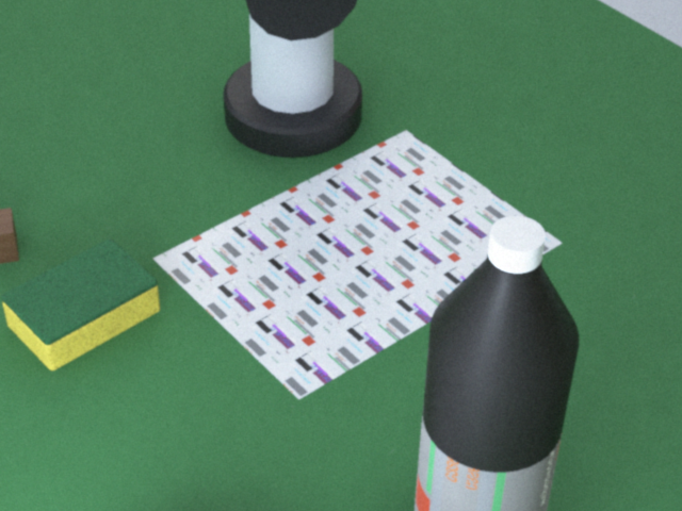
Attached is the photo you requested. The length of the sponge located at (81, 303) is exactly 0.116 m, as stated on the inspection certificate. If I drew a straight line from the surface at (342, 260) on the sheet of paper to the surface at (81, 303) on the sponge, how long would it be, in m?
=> 0.235 m
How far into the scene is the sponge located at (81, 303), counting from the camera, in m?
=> 1.098 m
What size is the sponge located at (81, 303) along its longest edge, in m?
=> 0.116 m
